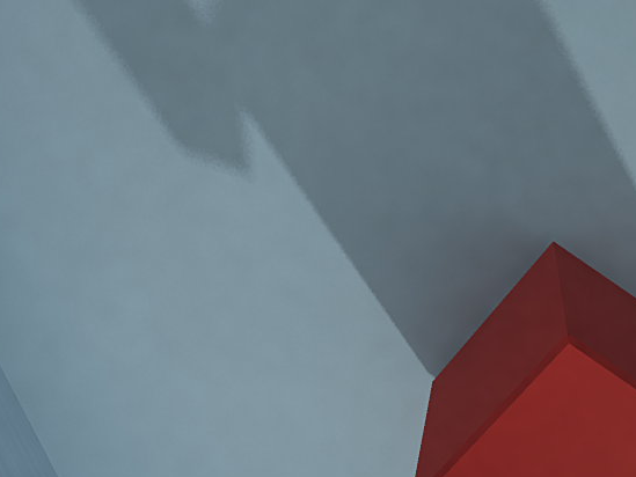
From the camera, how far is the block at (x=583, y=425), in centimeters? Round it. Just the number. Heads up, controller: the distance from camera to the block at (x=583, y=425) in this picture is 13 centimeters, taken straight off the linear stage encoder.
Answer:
13
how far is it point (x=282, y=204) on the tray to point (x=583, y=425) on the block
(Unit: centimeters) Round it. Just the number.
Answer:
9
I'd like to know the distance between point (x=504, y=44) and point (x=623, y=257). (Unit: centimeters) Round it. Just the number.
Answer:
5
